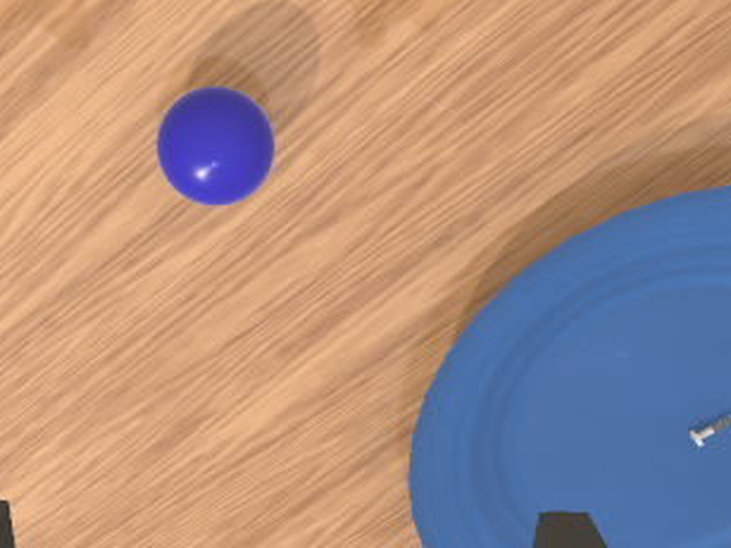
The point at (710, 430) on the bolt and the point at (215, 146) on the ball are 0.242 metres apart.
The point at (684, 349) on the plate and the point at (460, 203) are 0.113 metres apart.
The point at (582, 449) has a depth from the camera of 0.376 metres.
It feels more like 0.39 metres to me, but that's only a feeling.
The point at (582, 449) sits 0.376 metres from the camera.
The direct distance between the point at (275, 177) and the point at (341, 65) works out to 0.046 metres.
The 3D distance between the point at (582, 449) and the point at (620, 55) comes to 0.164 metres.
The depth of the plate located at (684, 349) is 0.361 metres.
